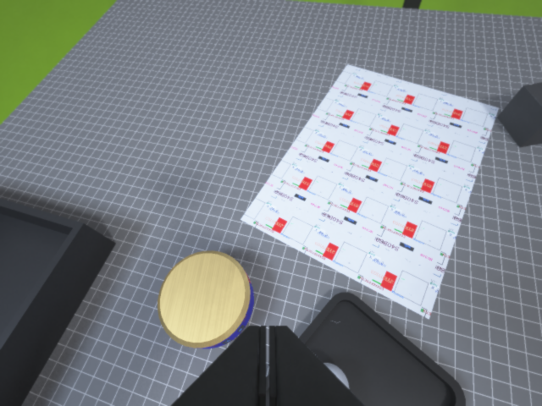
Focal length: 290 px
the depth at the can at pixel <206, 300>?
25.2cm
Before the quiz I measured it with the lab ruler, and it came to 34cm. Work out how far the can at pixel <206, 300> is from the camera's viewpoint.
34cm
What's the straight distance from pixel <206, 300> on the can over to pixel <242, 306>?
4.5cm
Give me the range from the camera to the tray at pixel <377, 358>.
33.5cm
